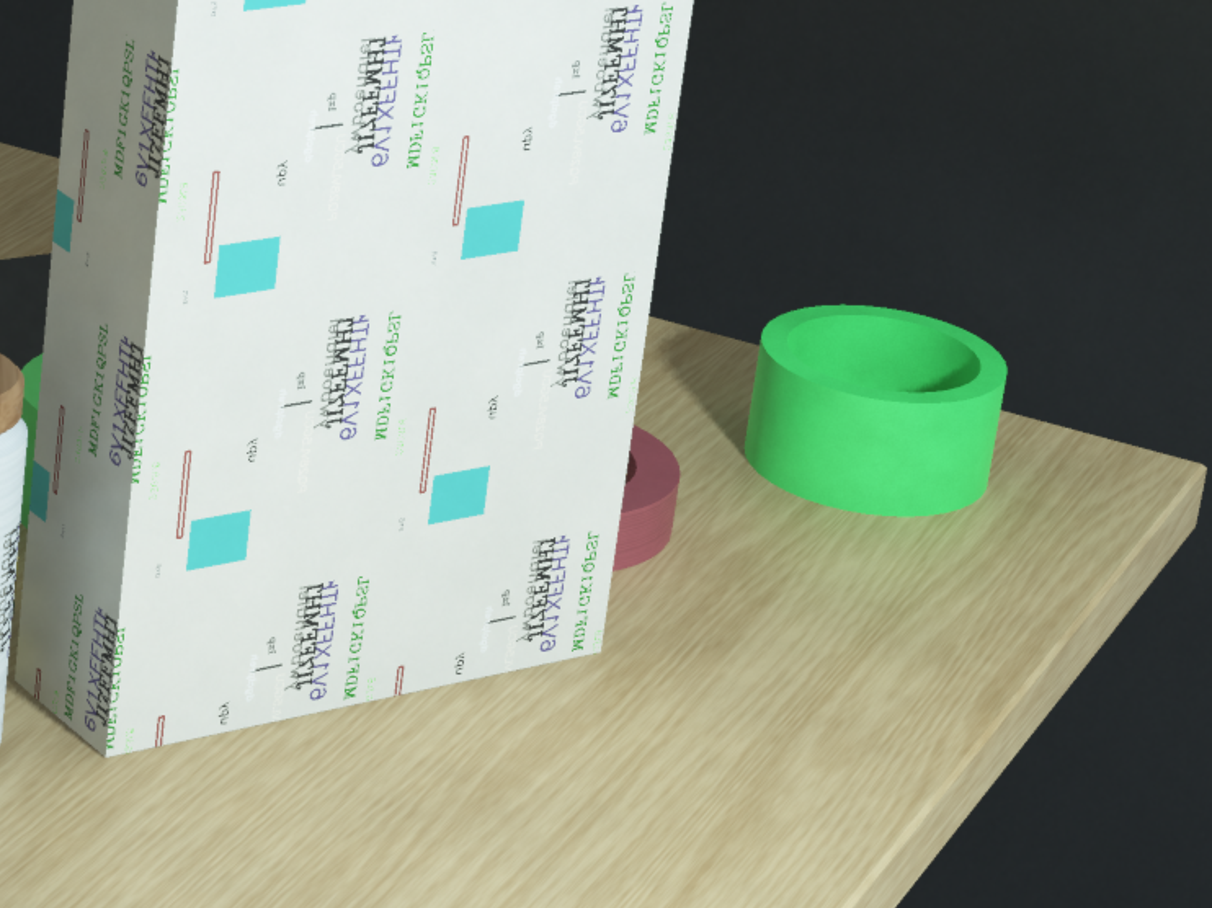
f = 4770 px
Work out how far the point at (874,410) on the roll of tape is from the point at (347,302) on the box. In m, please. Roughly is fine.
0.3 m
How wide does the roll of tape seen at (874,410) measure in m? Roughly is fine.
0.1 m
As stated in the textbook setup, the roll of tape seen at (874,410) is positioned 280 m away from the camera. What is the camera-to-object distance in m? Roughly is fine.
That 280 m doesn't fit this picture. I'd estimate 1.8 m.
